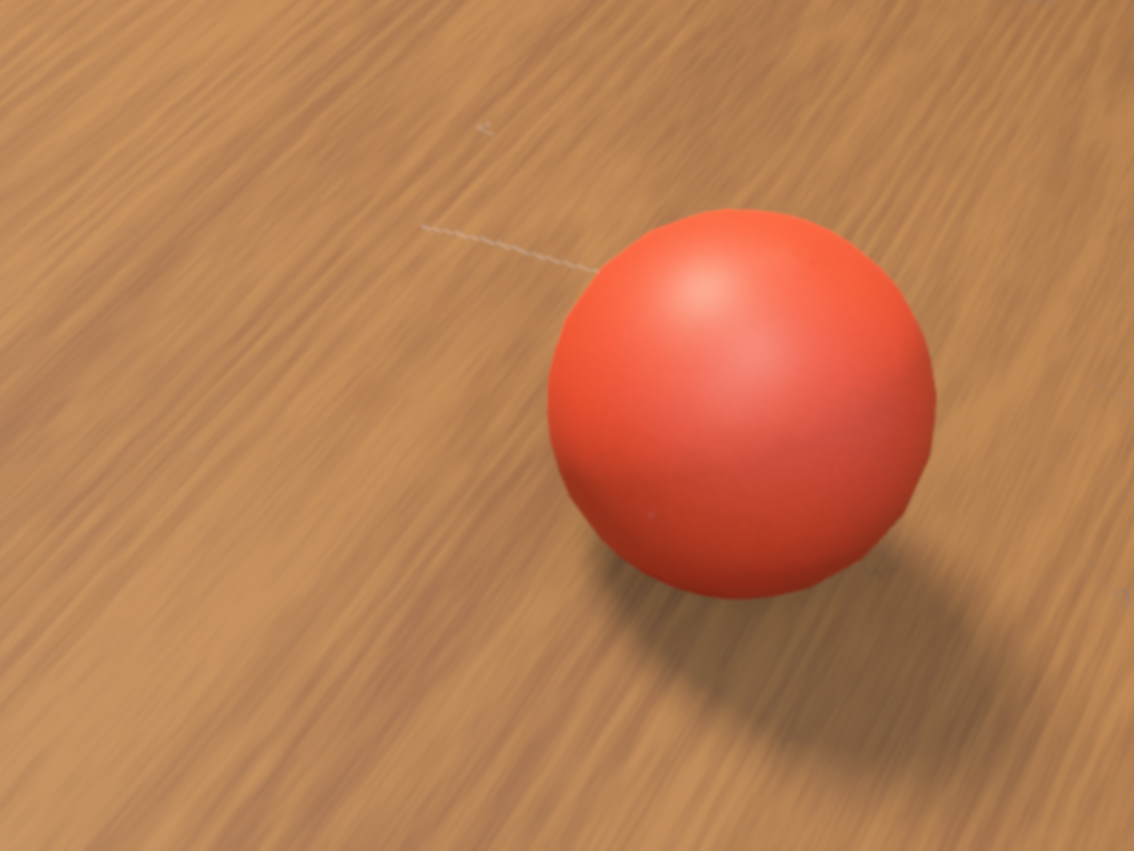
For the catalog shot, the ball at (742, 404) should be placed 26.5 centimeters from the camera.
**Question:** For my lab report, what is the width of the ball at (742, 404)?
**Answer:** approximately 4.2 centimeters

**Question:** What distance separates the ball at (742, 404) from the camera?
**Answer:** approximately 29.6 centimeters

